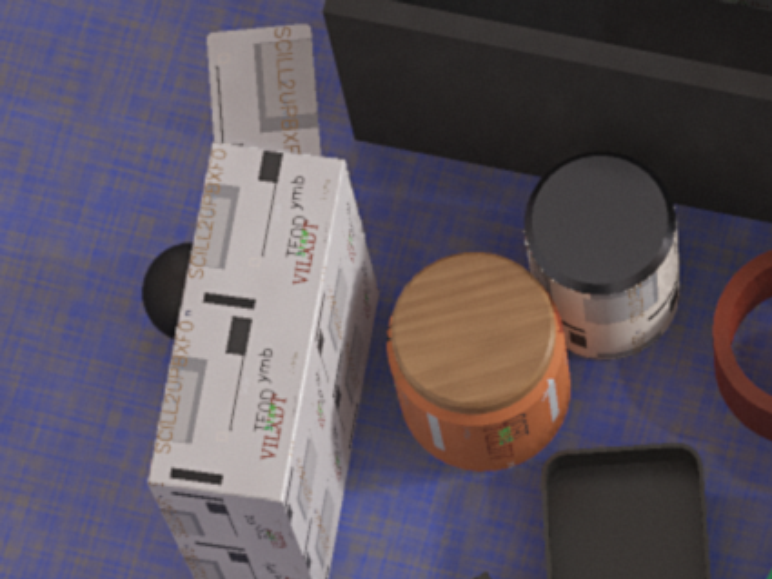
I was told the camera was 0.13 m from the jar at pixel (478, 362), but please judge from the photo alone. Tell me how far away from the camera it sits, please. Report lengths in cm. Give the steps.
Real size: about 8.4 cm
Opposite edges: (393, 376), (563, 347)
Apparent size = sqrt((563 - 393)^2 + (376 - 347)^2) = 172 px
Focal length: about 4230 px
Depth = focal length * real size / apparent size = 4230 * 8.4 / 172 = 206.6 cm
